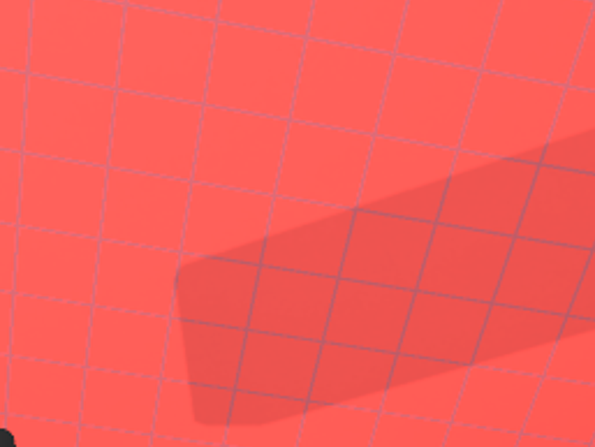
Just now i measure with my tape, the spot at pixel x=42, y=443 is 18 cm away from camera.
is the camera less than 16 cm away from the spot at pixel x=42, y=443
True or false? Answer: False
